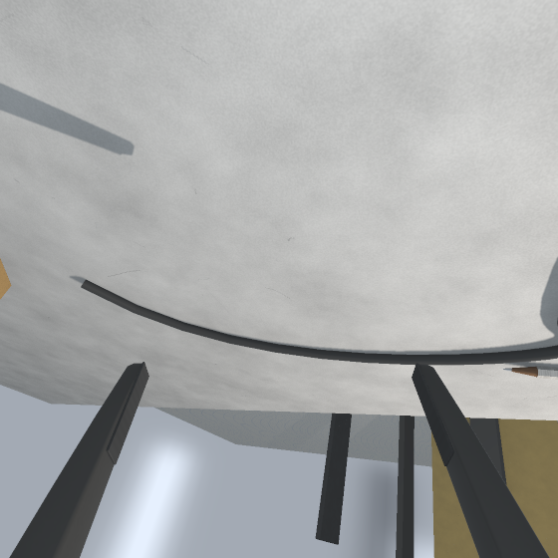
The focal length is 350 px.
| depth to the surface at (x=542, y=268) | 0.144 meters. |
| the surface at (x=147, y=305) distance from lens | 0.258 meters. |
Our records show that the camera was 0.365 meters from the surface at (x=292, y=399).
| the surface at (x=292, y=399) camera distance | 0.365 meters. |
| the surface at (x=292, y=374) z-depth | 0.306 meters. |
